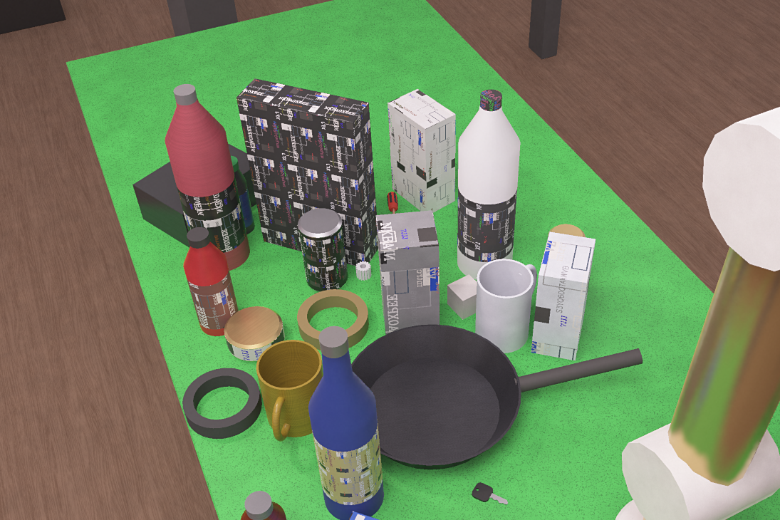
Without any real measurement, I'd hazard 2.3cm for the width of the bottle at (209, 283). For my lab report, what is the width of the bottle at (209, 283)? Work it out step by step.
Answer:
Depth ≈ 128.8 cm
Edges: (189, 286), (230, 276)
Apparent size = √((230 − 189)² + (286 − 276)²) = 42 px
Focal length ≈ 910 px
Physical size = depth × apparent size / focal length = 128.8 × 42 / 910 = 5.9 cm
